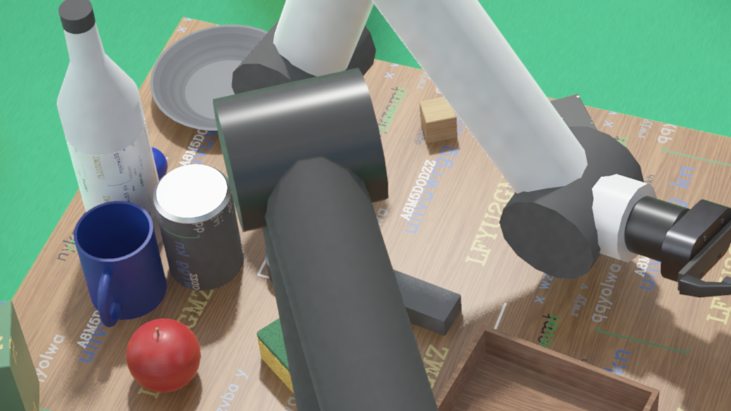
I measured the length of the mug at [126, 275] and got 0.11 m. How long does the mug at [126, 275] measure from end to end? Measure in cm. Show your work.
Real size = 11.0 cm, as given
So the length is 11.0 cm.
